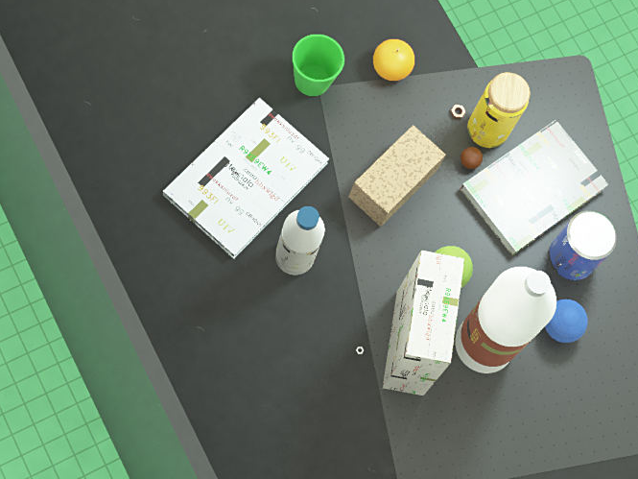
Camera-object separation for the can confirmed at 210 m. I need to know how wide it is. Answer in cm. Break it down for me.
210 m can't be right, so I'll go by the picture.
Distance from the camera ≈ 212.6 cm
Edges: (564, 228), (600, 262)
Apparent span = √((600 − 564)² + (262 − 228)²) = 50 px
Focal length ≈ 1490 px
Physical span = distance from the camera × apparent span ÷ focal length = 212.6 × 50 ÷ 1490 = 7.1 cm
